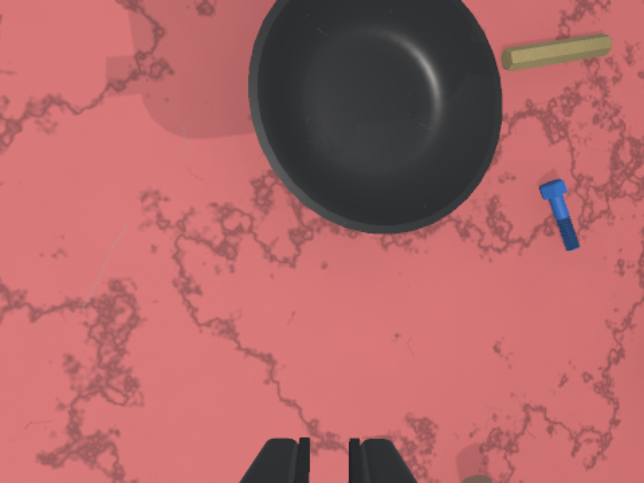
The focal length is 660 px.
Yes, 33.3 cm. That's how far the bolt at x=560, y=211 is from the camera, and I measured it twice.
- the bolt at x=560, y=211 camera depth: 33.3 cm
